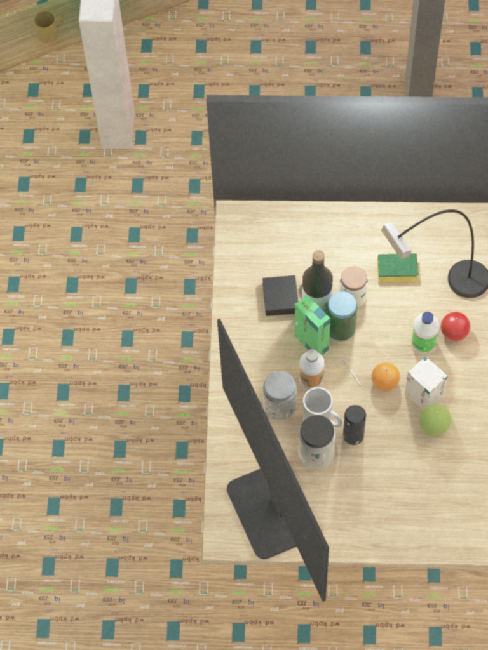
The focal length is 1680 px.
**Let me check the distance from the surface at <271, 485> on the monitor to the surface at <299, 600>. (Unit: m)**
about 1.07 metres

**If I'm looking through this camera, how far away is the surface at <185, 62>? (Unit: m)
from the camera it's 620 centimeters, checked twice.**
6.2 metres

